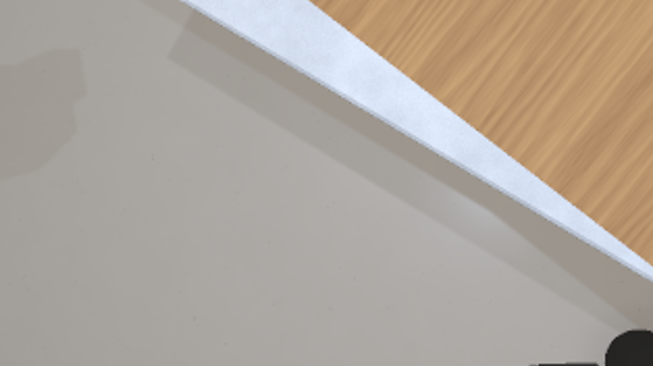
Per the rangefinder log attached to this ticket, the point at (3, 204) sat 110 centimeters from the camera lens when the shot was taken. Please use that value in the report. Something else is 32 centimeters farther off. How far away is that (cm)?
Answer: 142 centimeters.
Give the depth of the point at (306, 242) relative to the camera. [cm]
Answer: Approximately 104.2 centimeters.
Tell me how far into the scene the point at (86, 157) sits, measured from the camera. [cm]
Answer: Approximately 108 centimeters.
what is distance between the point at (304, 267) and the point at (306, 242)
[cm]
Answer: Approximately 3.5 centimeters.
